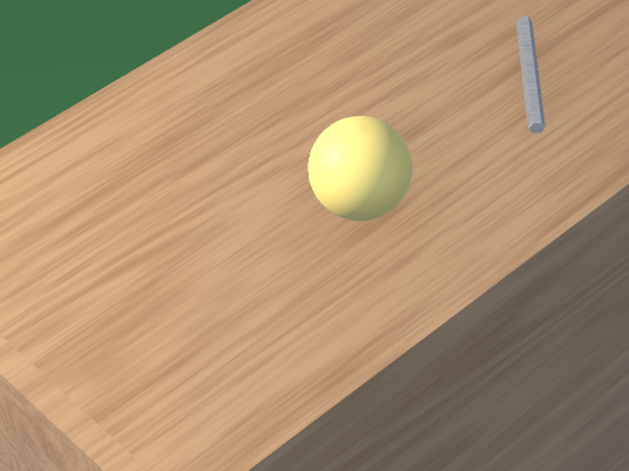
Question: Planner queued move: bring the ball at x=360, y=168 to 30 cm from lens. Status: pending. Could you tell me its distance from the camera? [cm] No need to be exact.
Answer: 59 cm

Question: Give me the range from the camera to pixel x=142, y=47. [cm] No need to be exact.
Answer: 288 cm

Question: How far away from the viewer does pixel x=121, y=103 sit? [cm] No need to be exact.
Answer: 69 cm

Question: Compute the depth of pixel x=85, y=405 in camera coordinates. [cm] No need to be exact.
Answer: 57 cm

